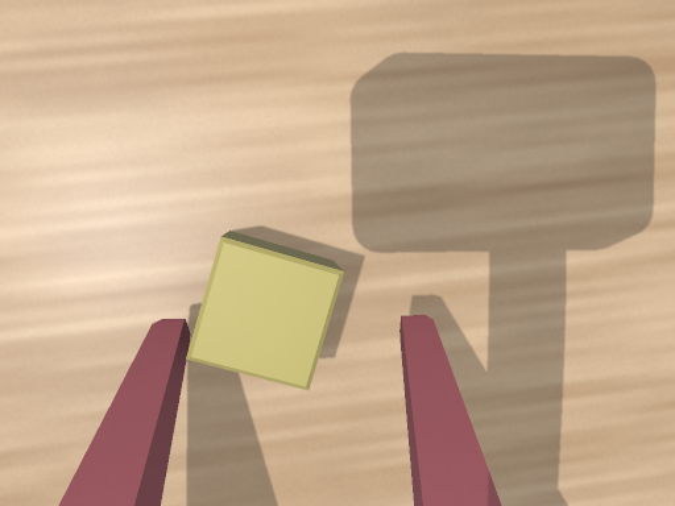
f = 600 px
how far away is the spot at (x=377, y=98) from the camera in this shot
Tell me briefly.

The depth is 12.8 cm.

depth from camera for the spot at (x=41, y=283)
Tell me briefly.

About 12.4 cm from the camera.

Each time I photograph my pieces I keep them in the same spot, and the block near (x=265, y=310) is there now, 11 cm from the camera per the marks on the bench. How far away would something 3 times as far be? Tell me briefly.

That comes to 33 cm.

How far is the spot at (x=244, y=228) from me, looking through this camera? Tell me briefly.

It's 13.2 cm away.

